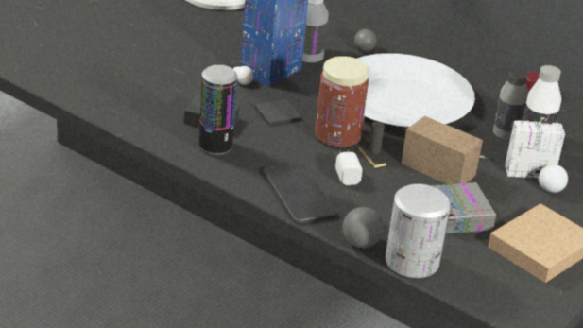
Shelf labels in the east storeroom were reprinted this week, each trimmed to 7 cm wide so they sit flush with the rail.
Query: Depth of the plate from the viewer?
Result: approx. 216 cm
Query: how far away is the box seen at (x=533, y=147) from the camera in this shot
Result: approx. 193 cm
